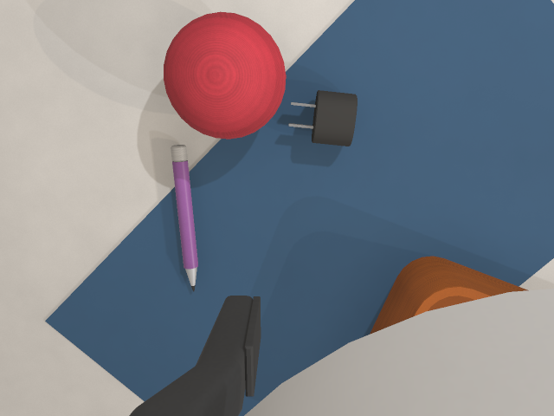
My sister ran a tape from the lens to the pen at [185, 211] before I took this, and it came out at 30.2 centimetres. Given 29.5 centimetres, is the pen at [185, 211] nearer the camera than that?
no

